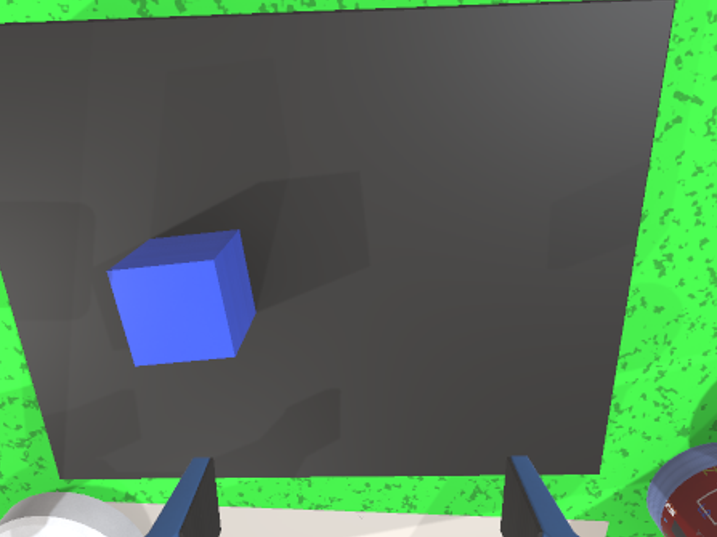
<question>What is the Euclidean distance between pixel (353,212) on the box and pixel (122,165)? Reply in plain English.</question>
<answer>The direct distance between pixel (353,212) on the box and pixel (122,165) works out to 7.6 centimetres.</answer>
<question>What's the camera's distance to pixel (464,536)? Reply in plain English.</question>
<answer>Measured from the camera, pixel (464,536) is 29.8 centimetres away.</answer>
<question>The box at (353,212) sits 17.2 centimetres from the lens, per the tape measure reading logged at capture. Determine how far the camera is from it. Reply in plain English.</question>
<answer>The box at (353,212) is at a depth of 17.2 centimetres.</answer>
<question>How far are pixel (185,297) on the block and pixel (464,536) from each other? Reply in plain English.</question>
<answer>From pixel (185,297) on the block to pixel (464,536) it is 23.6 centimetres.</answer>
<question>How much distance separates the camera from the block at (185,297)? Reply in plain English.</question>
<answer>Relative to the camera, the block at (185,297) sits at a depth of 15 centimetres.</answer>
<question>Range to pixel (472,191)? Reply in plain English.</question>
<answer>Pixel (472,191) sits 16.9 centimetres from the camera.</answer>
